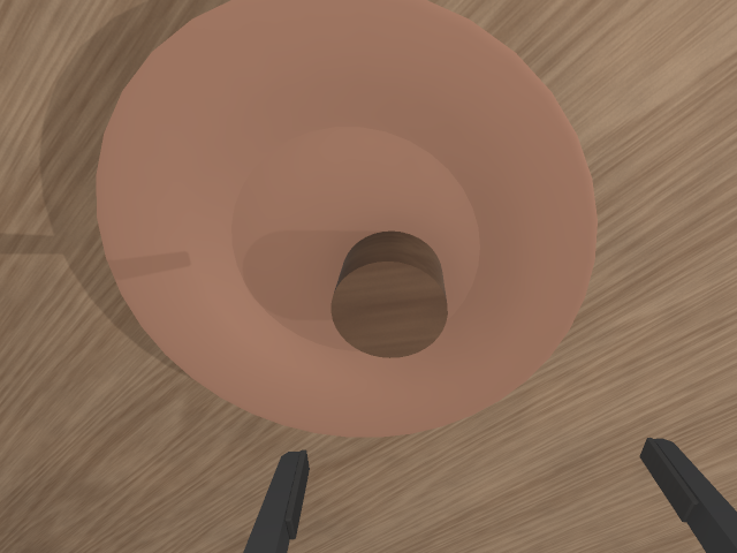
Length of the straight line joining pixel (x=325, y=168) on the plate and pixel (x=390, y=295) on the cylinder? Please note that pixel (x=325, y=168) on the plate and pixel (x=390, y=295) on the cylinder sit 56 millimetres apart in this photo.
56 millimetres
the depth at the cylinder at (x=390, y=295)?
149 millimetres
